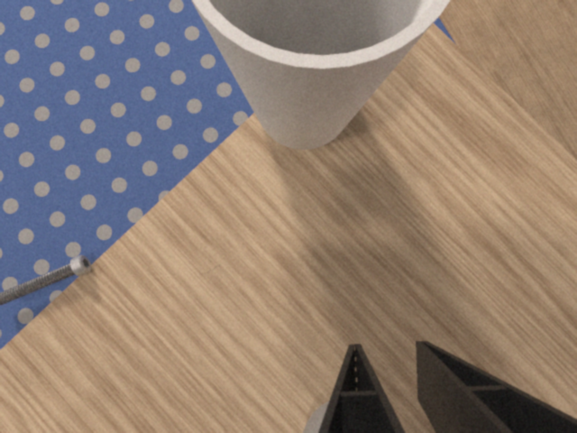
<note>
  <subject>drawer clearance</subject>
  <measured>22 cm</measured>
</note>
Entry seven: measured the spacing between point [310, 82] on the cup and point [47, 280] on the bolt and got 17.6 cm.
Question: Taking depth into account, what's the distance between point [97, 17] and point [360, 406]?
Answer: 24.3 cm

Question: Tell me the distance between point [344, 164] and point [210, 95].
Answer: 8.5 cm

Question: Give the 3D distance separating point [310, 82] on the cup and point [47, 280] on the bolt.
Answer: 17.6 cm

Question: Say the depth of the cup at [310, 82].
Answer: 10.4 cm

